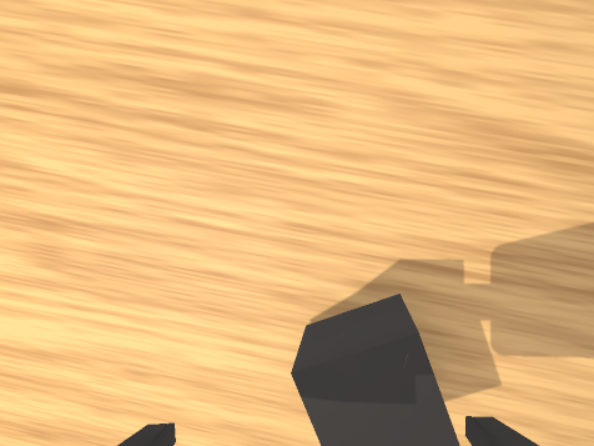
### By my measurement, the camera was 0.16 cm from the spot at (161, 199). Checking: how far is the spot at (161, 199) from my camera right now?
Roughly 18.4 cm. The 0.16 cm figure must have the wrong number or unit.

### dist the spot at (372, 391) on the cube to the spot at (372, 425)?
1.3 cm or so.

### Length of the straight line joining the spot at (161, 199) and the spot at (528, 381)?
My estimate is 19.7 cm.

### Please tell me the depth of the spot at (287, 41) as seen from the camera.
It's 16.9 cm away.

